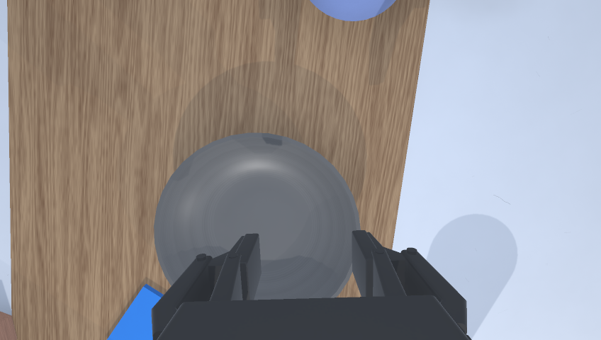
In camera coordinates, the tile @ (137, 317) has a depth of 9 inches.
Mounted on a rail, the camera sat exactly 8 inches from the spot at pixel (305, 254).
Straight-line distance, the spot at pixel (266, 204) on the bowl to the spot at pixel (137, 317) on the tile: 6 inches.
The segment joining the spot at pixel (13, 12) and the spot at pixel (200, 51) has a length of 6 inches.
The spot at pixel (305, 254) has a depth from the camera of 8 inches.
